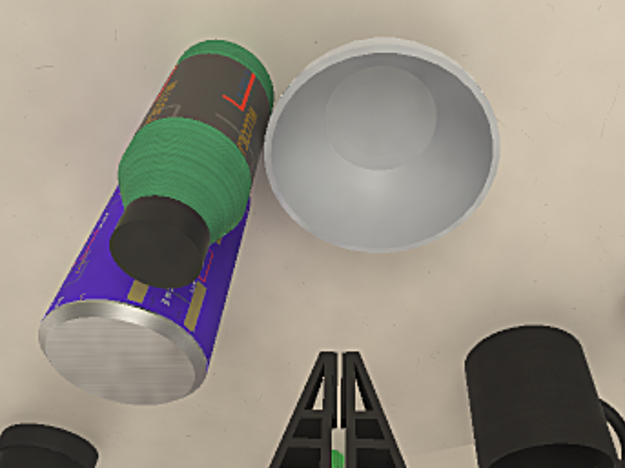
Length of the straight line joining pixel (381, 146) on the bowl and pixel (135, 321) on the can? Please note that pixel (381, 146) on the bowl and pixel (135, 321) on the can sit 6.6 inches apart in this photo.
I get 6.6 inches.
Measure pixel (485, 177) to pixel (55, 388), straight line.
17.4 inches
